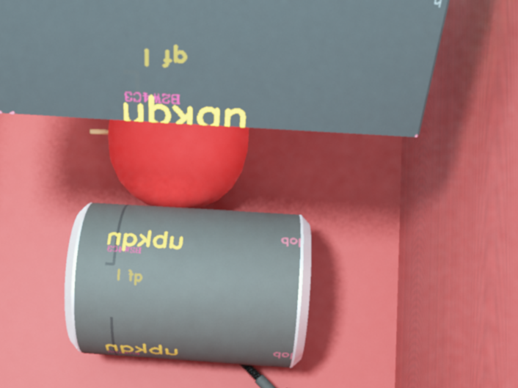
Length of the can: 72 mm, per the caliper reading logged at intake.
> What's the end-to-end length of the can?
72 mm
